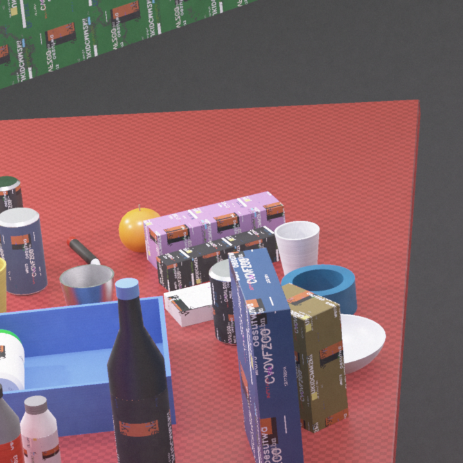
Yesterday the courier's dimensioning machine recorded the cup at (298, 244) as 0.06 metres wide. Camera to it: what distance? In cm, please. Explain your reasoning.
Physical size ≈ 6.0 cm (from the question)
Edge pixels: (278, 250), (318, 241)
Size in the image = √((318 − 278)² + (250 − 241)²) = 41 px
Focal length ≈ 3030 px
Depth = focal length × physical size ÷ size in the image = 3030 × 6.0 ÷ 41 = 443.4 cm
